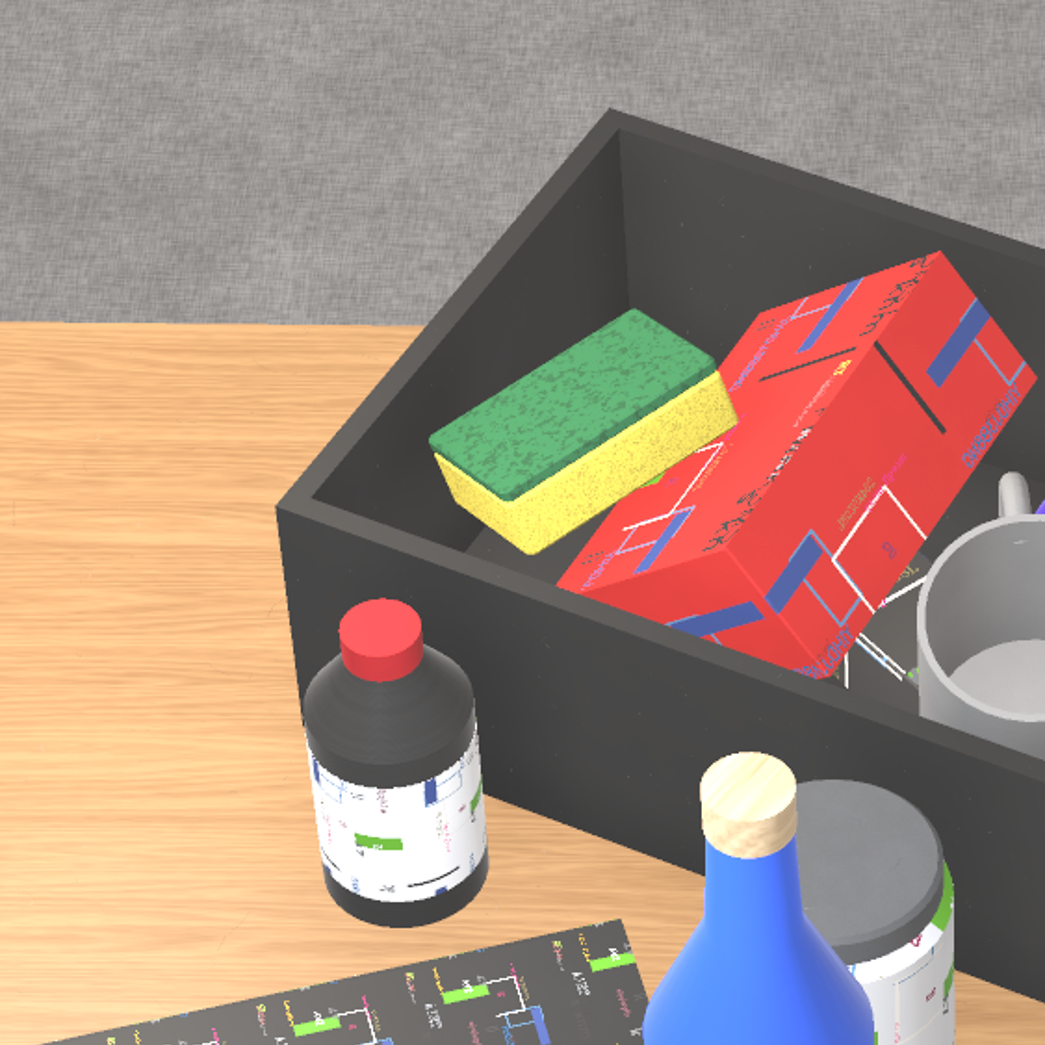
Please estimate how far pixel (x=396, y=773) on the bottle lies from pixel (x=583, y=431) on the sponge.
approximately 0.16m

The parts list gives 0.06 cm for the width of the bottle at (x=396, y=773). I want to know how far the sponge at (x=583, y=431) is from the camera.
approximately 2.12m

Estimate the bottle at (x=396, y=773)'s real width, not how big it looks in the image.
Roughly 0.06m. The 0.06 cm figure must have the wrong number or unit.

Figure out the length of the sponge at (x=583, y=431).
approximately 0.11m

